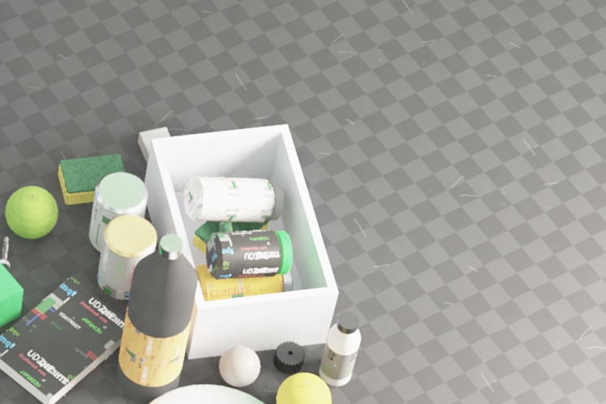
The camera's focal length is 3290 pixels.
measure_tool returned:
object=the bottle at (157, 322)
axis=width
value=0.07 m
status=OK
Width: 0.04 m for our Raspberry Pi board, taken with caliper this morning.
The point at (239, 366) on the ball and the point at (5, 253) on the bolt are 0.31 m apart.
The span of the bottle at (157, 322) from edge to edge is 0.07 m.
